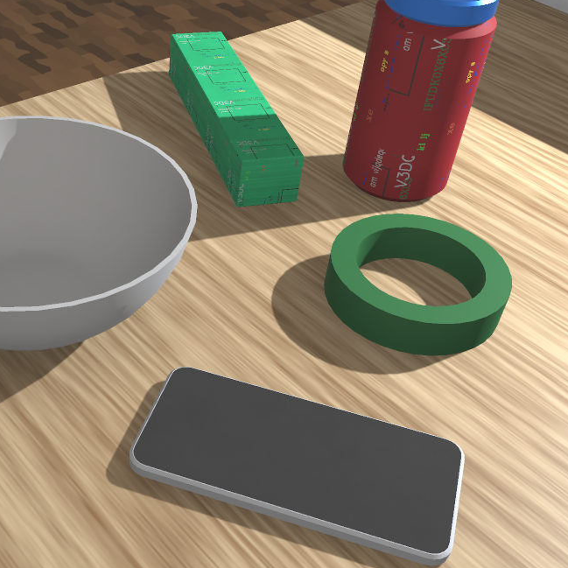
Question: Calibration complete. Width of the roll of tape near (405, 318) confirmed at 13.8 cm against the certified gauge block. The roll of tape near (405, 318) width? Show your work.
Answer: Real span ≈ 13.8 cm (as stated)
There's nothing to calculate: the width is 13.8 cm.
